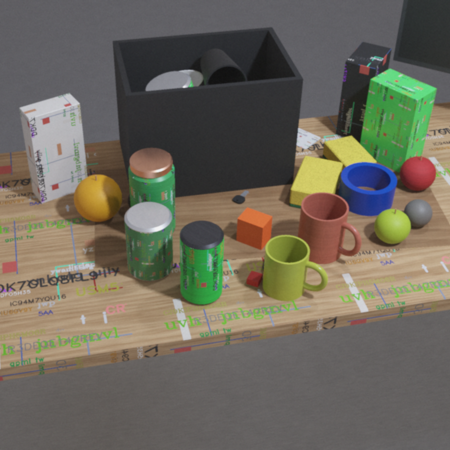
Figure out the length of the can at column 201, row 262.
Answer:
132 millimeters
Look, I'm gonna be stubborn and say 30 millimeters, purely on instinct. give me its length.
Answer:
132 millimeters
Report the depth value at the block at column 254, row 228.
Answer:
1307 millimeters
